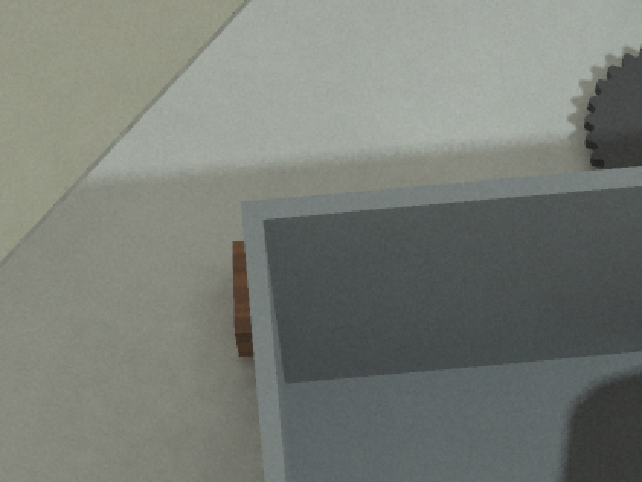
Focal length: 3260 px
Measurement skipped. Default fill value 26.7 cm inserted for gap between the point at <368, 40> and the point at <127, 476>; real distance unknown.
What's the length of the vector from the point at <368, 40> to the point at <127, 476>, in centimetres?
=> 14.9 cm
